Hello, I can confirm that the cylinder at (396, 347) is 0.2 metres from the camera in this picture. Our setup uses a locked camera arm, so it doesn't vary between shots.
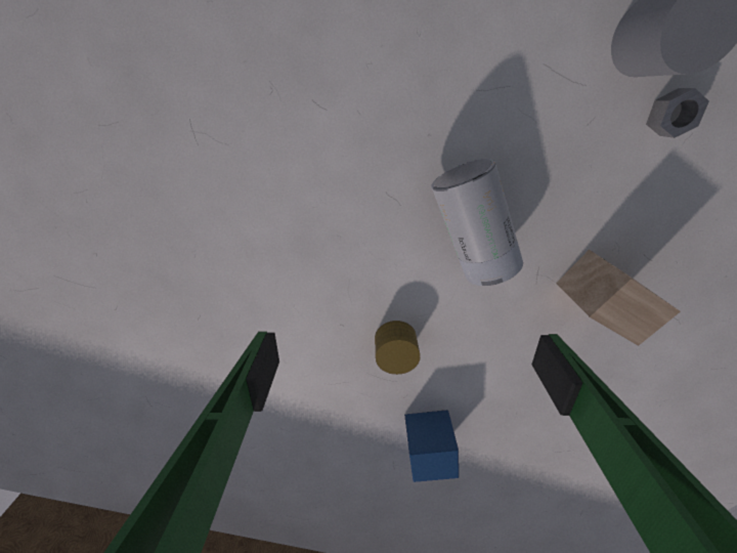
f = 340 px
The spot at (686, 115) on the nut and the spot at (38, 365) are 0.4 metres apart.
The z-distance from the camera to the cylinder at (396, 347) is 0.2 metres.
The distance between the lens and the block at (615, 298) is 0.17 metres.
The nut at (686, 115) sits 0.16 metres from the camera.
